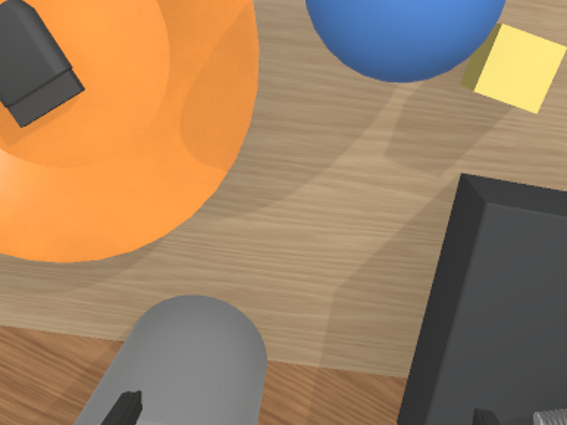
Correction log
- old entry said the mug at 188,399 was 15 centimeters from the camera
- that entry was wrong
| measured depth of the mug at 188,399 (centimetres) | 21 |
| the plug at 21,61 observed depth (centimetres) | 24 |
